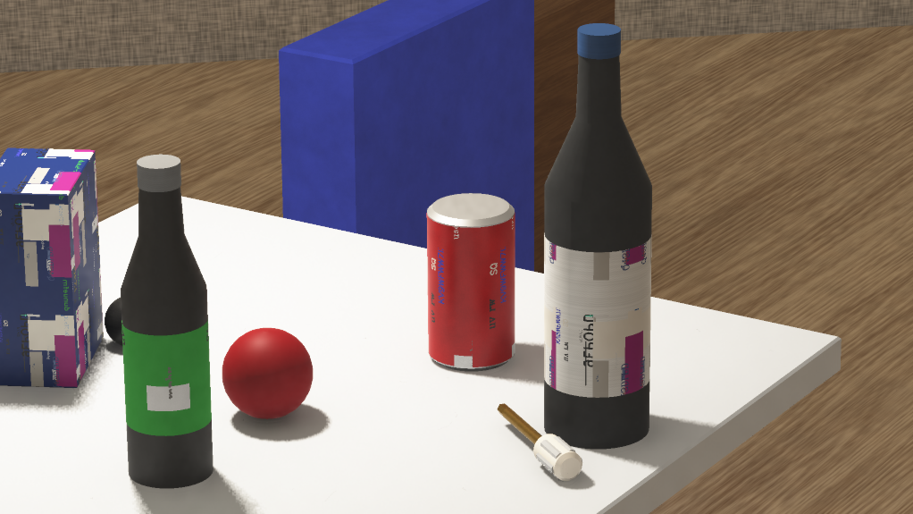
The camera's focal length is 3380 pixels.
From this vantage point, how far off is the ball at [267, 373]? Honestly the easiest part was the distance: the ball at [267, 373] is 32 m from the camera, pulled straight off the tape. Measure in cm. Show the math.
32 m can't be right, so I'll go by the picture.
Physical size ≈ 6.5 cm
Opposite edges: (227, 353), (307, 393)
Size in the image = √((307 − 227)² + (393 − 353)²) = 89 px
Depth = focal length × physical size ÷ size in the image = 3380 × 6.5 ÷ 89 = 246.9 cm
